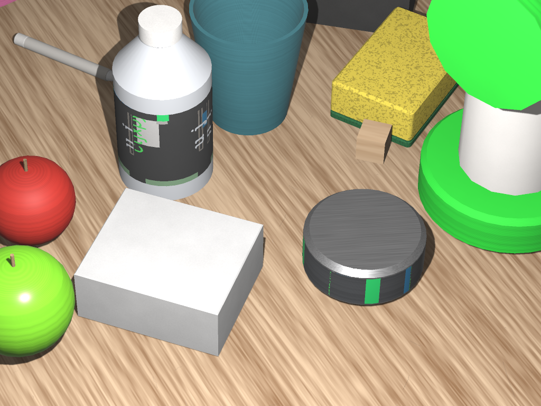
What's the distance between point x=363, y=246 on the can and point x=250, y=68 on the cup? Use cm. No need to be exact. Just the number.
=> 16
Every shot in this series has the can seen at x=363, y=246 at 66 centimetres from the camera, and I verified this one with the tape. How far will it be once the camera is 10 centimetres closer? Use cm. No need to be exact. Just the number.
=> 56
